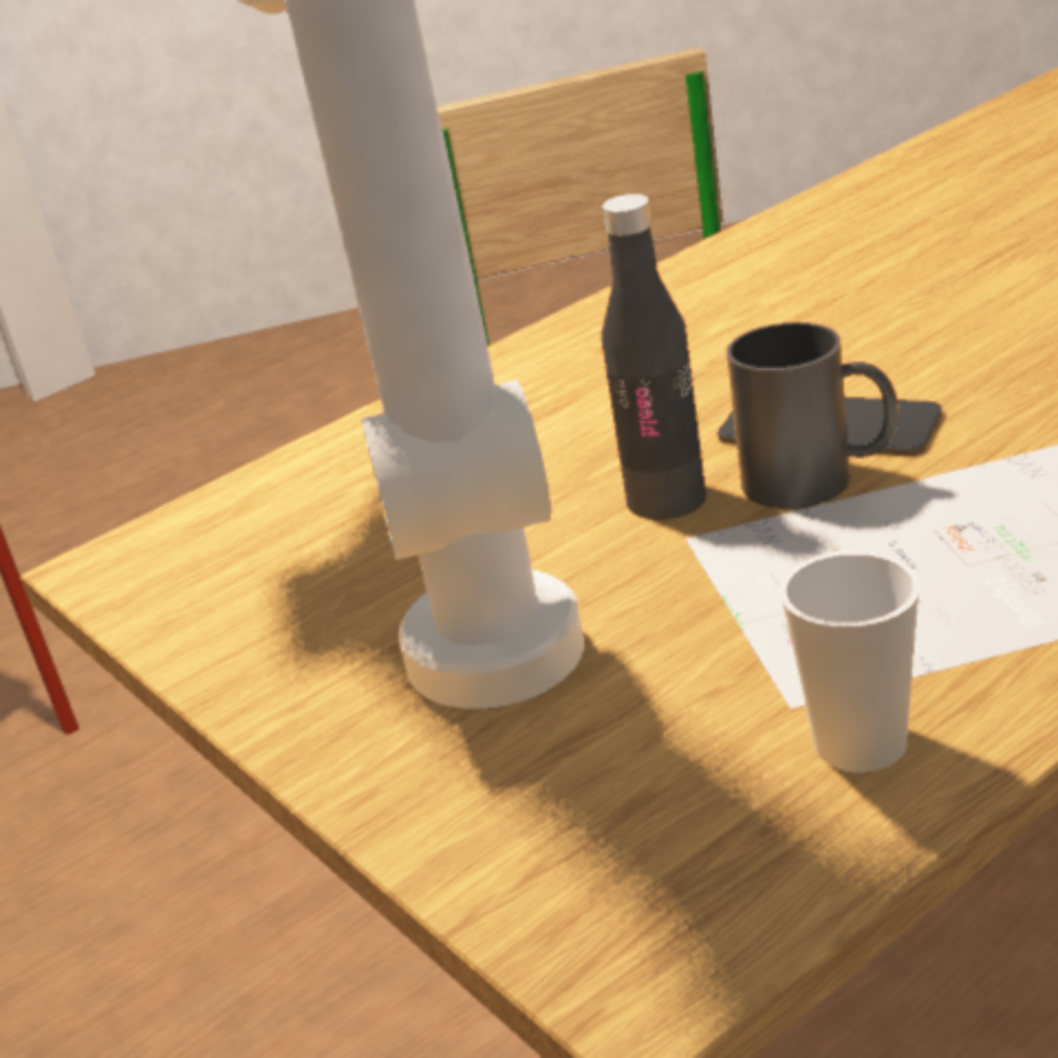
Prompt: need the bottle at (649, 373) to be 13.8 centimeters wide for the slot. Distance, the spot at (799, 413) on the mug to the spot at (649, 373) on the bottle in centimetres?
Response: About 10.6 centimeters, straight-line.

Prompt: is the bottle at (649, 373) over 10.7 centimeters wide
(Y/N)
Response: N

